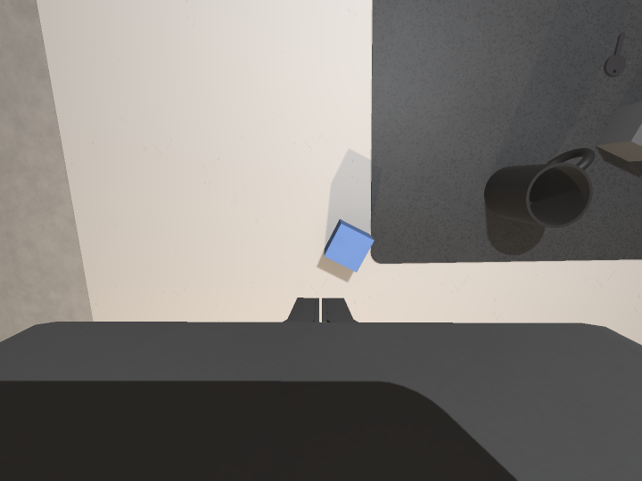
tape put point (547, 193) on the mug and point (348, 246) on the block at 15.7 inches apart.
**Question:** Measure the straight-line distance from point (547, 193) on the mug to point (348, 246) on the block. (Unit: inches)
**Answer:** 15.7 inches

